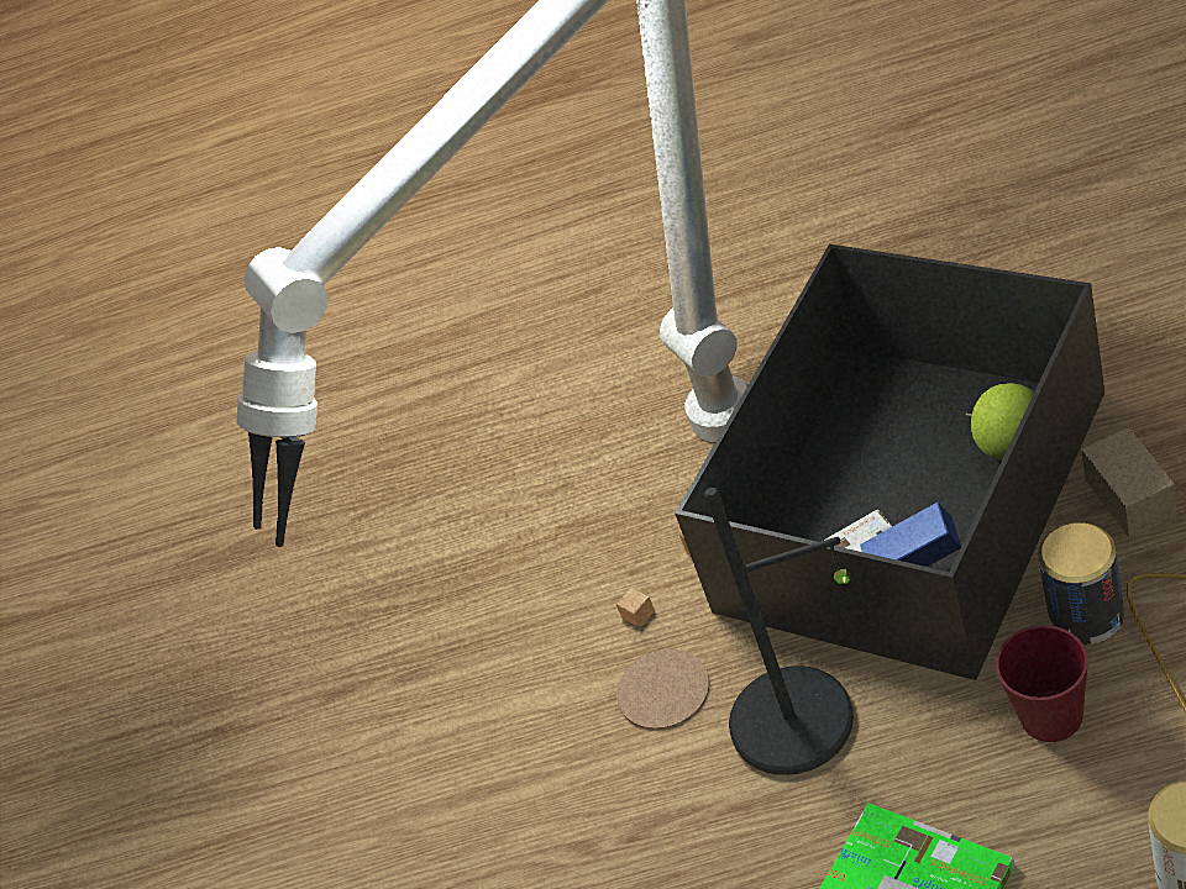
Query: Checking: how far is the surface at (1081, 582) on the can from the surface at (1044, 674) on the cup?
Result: 10 cm
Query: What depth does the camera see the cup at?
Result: 198 cm
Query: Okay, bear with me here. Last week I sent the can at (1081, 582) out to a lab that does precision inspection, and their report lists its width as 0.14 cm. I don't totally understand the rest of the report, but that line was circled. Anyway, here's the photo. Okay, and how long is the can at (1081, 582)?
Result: 13 cm
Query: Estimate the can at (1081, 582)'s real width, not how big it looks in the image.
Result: 0.14 cm can't be right. It looks like about 7 cm.
